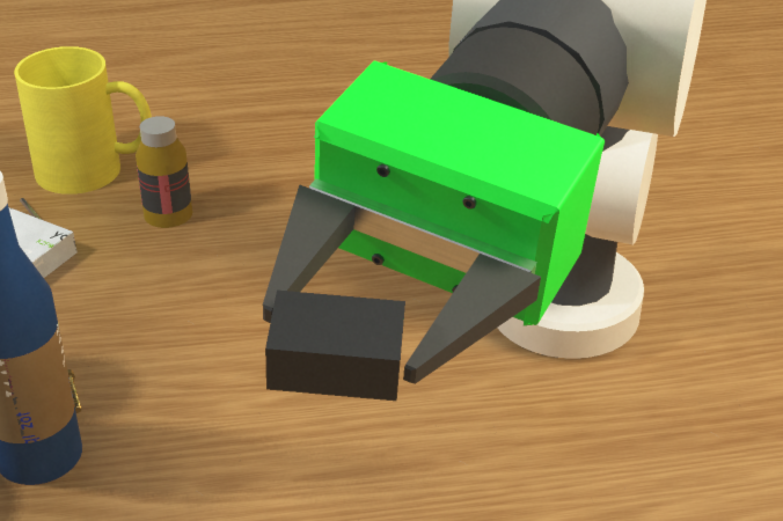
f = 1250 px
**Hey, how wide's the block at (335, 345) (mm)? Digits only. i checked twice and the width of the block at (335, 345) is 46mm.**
46

